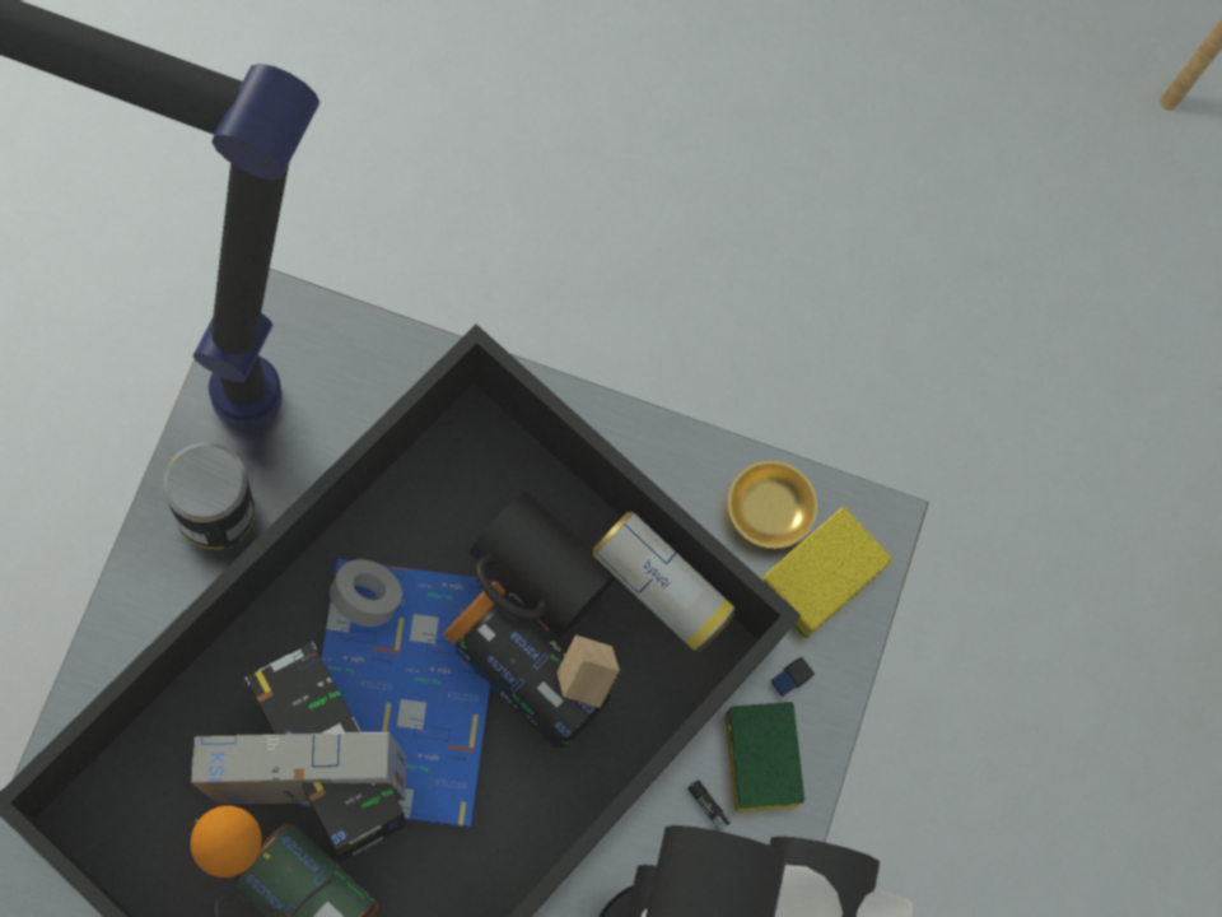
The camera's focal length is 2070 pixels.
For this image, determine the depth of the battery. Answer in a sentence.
Seen from the camera, the battery lies at a depth of 190 cm.
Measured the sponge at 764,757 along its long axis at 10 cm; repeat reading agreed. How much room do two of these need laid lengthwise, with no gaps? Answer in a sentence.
It works out to 20 cm.
